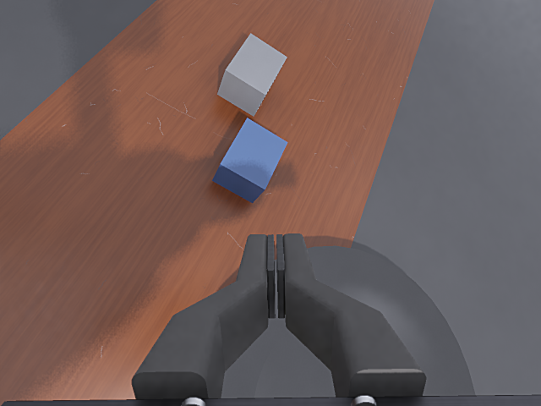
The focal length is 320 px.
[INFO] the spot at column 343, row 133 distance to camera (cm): 31.9
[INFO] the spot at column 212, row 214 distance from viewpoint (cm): 24.4
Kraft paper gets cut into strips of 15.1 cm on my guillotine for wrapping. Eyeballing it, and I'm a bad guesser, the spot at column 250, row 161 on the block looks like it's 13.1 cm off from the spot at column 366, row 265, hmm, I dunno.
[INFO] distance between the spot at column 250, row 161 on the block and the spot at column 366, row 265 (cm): 12.3
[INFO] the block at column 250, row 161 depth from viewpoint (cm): 23.6
